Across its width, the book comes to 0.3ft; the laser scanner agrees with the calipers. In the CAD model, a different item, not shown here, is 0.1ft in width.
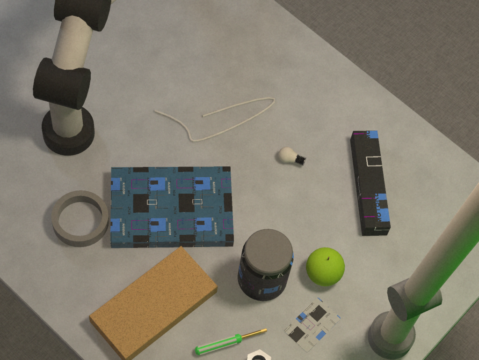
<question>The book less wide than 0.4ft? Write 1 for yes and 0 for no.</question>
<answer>1</answer>
